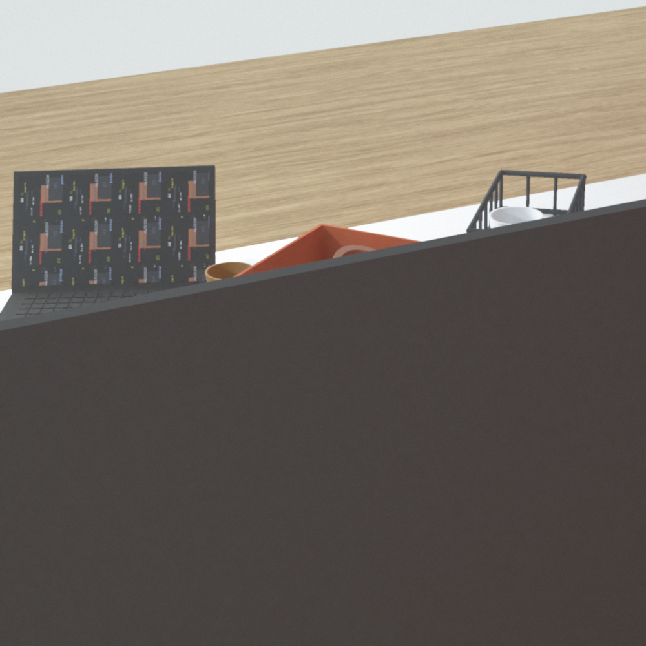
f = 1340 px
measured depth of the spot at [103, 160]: 5.12 meters
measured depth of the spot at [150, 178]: 2.1 meters
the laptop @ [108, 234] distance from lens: 2.08 meters
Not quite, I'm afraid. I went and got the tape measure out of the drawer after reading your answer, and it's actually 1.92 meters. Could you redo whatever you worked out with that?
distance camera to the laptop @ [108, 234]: 1.92 meters
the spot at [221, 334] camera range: 1.17 meters
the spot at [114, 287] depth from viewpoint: 1.91 meters
